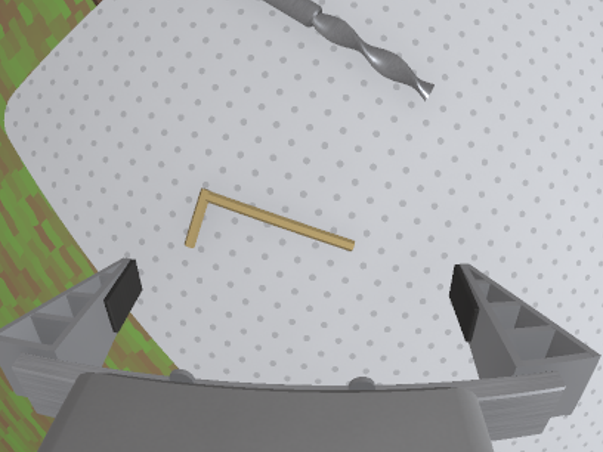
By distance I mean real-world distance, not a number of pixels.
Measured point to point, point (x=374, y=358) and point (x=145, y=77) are 13.3 centimeters apart.
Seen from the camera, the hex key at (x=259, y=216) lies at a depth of 15.2 centimeters.
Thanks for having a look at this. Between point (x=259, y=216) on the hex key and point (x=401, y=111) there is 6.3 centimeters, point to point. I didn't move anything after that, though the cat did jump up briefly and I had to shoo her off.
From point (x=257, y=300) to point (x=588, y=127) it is 14.7 centimeters.
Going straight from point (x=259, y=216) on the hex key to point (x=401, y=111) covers 6.3 centimeters.
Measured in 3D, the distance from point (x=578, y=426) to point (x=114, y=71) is 25.3 centimeters.
